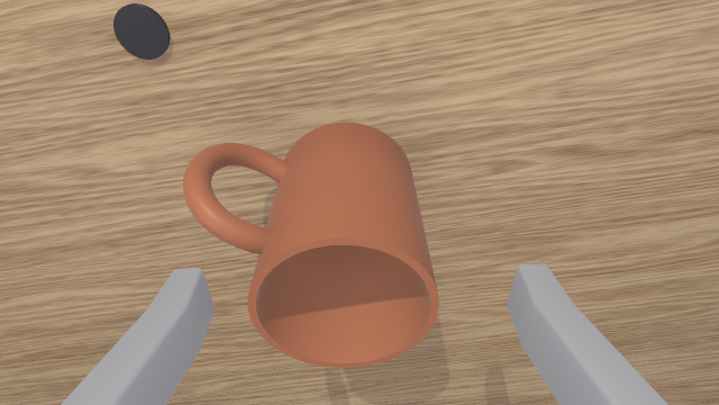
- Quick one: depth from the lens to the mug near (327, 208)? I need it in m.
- 0.15 metres
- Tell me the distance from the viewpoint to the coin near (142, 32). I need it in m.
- 0.181 metres
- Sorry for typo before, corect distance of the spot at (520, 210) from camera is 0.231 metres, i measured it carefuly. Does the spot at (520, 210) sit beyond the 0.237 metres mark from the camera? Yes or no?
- no
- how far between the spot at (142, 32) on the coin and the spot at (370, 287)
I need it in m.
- 0.144 metres
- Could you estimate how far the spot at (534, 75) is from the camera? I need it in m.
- 0.189 metres
